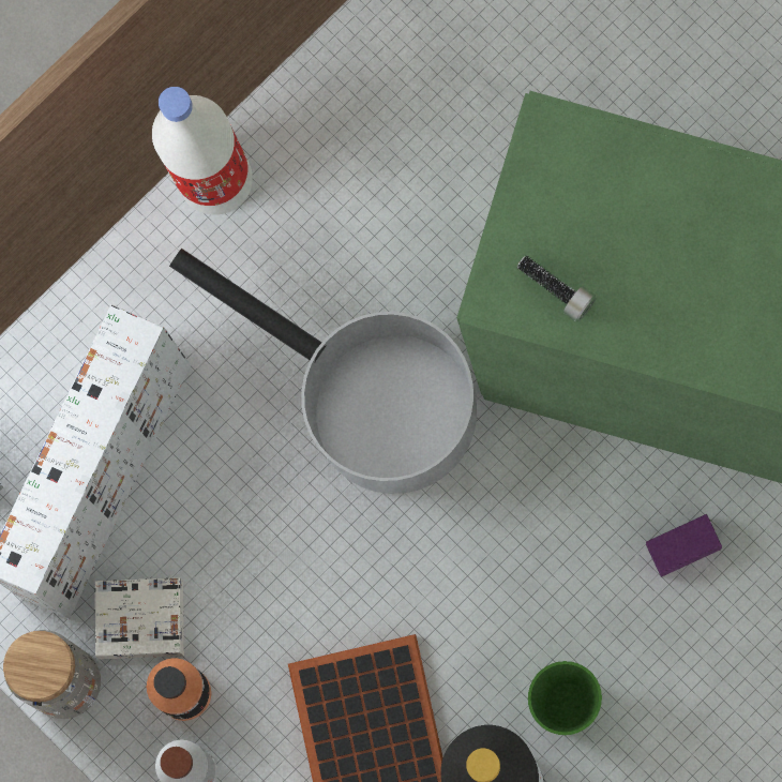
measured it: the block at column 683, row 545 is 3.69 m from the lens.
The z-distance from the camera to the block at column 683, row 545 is 3.69 m.
